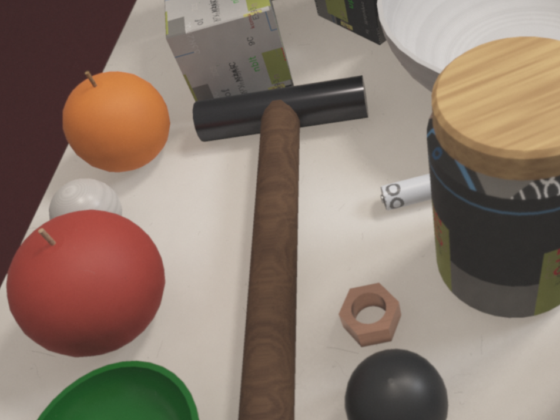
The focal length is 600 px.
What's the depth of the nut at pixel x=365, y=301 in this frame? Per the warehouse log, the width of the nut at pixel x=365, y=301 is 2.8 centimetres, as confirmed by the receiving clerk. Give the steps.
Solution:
Physical span ~ 2.8 cm (your figure)
Edge pixels: (341, 320), (399, 309)
Apparent span = sqrt((399 - 341)**2 + (320 - 309)**2) = 59 px
Depth = focal length * physical span / apparent span = 600 * 2.8 / 59 = 28.5 cm
